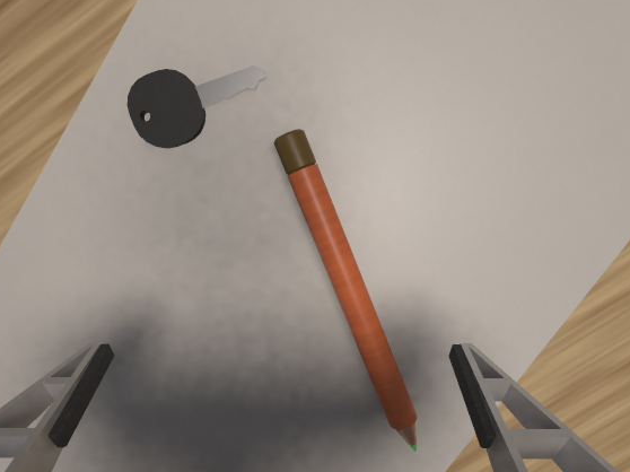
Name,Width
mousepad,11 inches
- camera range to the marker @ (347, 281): 6 inches
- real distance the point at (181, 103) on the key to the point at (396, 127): 3 inches
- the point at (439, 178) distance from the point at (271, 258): 3 inches
